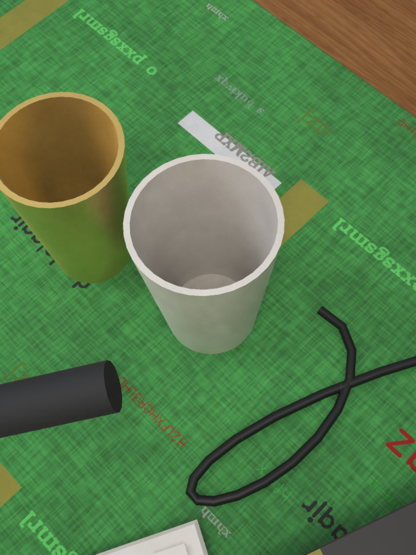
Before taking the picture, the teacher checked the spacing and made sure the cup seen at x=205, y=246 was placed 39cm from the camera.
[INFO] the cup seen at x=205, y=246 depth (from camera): 39cm
